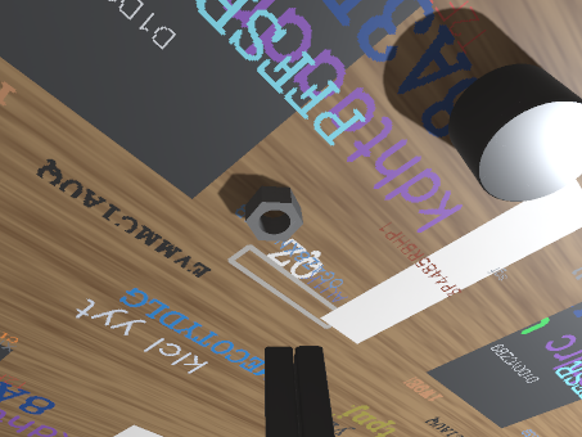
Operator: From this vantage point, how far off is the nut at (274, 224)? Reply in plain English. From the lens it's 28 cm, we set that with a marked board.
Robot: 28 cm from the camera.
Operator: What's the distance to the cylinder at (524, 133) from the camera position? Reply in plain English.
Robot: 21 cm.
